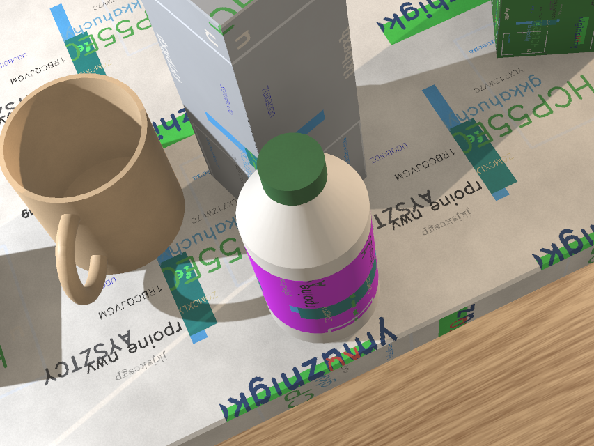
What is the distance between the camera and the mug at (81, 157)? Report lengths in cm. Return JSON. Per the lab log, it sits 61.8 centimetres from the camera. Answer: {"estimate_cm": 61.8}
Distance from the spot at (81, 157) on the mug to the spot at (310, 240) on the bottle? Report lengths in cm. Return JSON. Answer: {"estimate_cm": 22.3}
